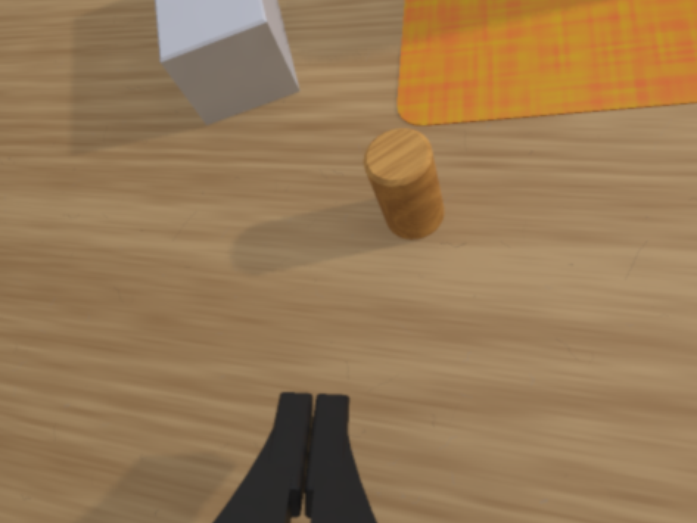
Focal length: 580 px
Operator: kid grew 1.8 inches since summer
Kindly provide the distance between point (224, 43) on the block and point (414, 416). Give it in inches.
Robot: 6.1
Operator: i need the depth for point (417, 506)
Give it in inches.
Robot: 6.7
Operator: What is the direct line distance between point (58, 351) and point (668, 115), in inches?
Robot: 9.6
